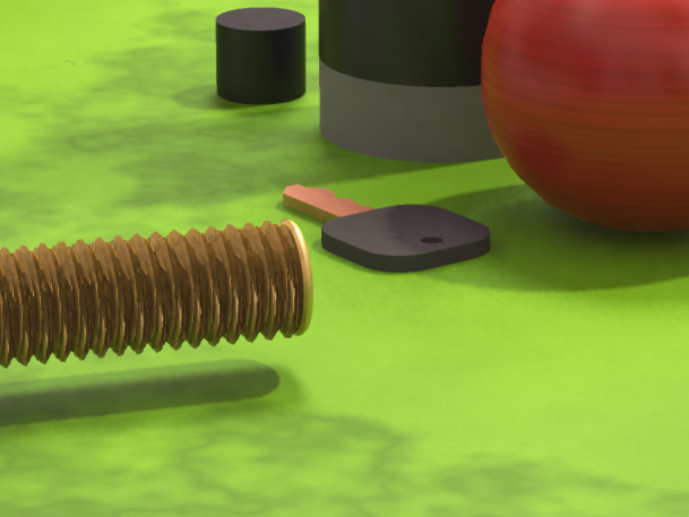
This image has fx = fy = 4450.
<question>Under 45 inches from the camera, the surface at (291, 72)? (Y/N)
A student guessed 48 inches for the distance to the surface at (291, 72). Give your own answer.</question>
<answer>Y.</answer>
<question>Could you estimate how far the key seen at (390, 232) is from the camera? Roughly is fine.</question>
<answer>31 inches.</answer>
